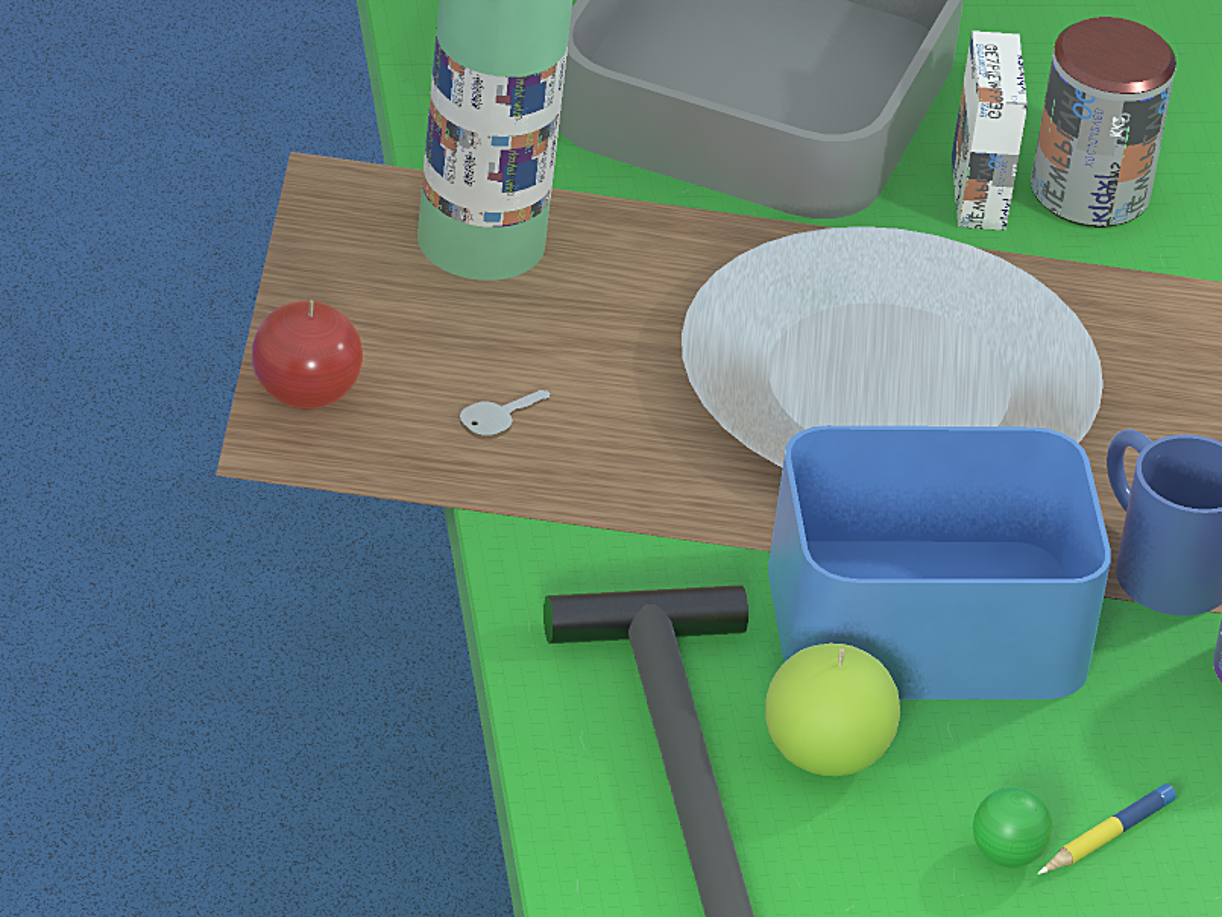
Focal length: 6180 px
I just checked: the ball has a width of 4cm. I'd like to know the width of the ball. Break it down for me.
Actual size ≈ 4.0 cm (your figure)
There's nothing to calculate: the width is 4.0 cm.
